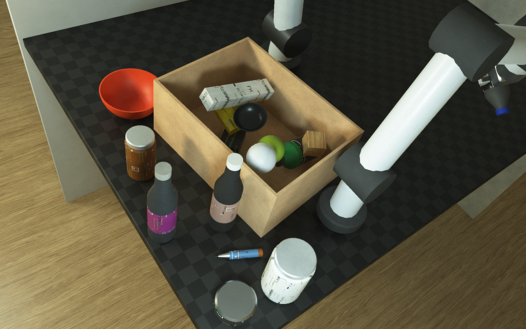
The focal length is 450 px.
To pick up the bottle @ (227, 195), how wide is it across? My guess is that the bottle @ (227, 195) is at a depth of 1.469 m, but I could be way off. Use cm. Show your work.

Distance from the camera ≈ 90.4 cm
Endpoints: (213, 189), (241, 195)
Size in the image = √((241 − 213)² + (195 − 189)²) = 29 px
Physical size = distance from the camera × size in the image / focal length = 90.4 × 29 / 450 = 5.8 cm
